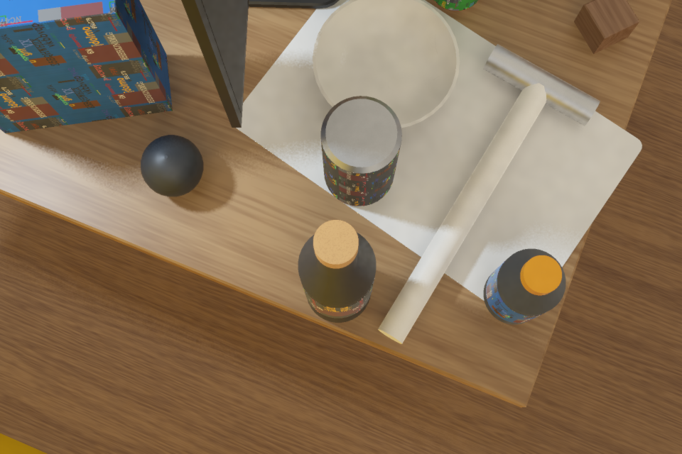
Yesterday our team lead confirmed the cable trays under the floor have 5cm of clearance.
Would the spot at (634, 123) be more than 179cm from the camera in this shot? No
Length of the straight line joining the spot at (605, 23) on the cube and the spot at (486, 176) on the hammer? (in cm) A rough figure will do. It's about 19cm.
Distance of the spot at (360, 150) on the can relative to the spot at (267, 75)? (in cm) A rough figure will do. My estimate is 19cm.
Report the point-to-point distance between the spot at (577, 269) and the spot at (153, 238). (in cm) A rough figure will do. It's about 83cm.
